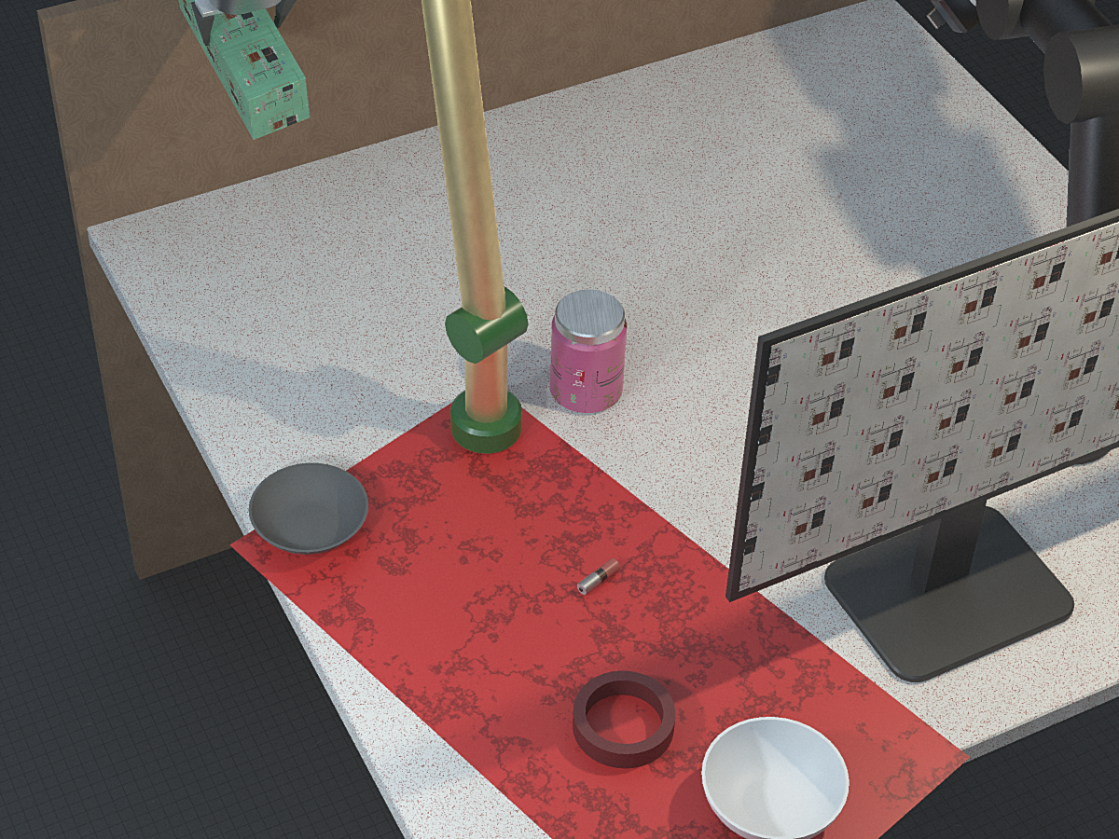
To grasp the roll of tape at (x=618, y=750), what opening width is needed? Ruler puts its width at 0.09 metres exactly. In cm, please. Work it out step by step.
Actual span ≈ 9.0 cm (as stated)
So the width is 9.0 cm.
